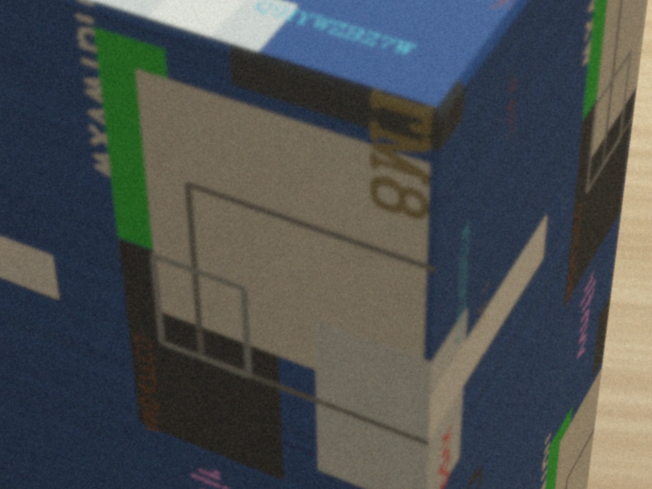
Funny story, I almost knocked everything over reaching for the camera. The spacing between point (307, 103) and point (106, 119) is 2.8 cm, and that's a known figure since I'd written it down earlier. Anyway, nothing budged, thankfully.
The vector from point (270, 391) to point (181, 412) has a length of 1.7 cm.
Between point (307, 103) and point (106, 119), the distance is 2.8 cm.
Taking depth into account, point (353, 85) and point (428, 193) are 1.4 cm apart.
